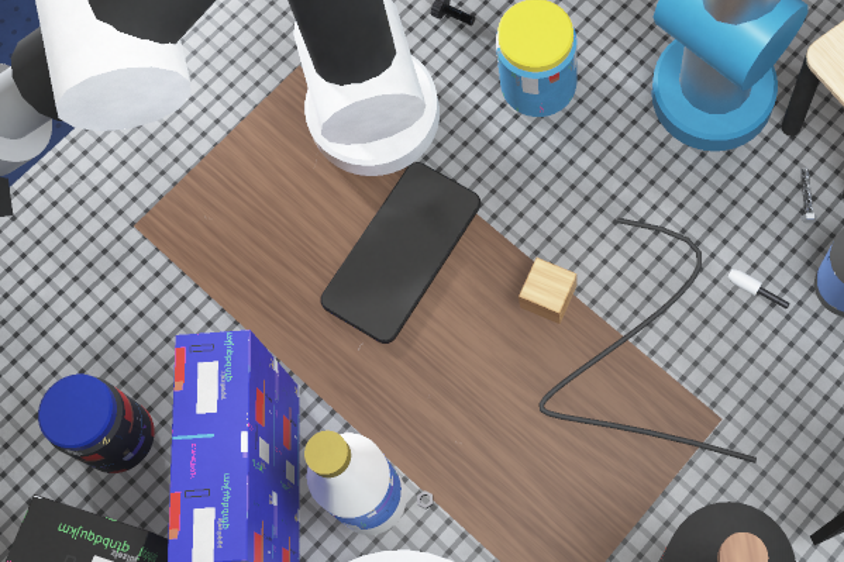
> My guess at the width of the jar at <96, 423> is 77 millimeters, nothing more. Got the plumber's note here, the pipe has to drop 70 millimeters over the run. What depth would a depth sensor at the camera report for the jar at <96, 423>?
about 1098 millimeters
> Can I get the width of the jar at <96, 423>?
about 63 millimeters
